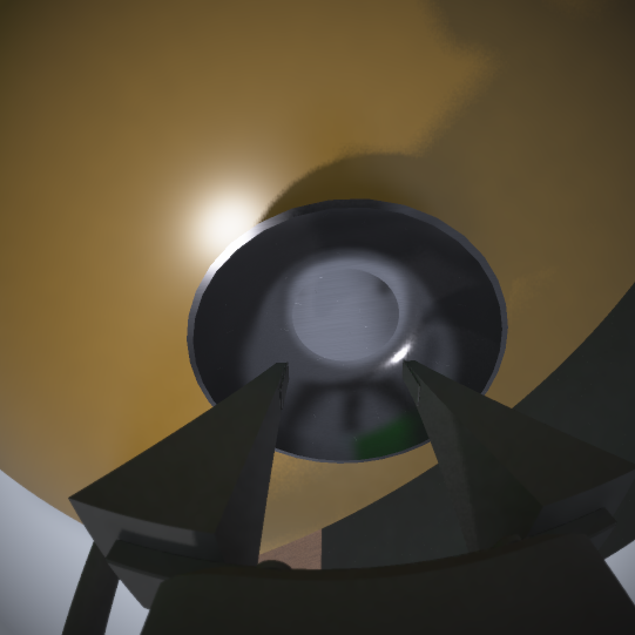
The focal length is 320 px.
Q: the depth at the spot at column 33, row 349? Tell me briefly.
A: Maybe 20.4 cm.
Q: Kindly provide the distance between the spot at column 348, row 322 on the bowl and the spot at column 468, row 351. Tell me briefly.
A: Roughly 6.7 cm in a straight line.
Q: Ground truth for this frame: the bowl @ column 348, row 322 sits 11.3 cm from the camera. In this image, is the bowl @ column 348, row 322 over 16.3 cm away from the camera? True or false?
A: false
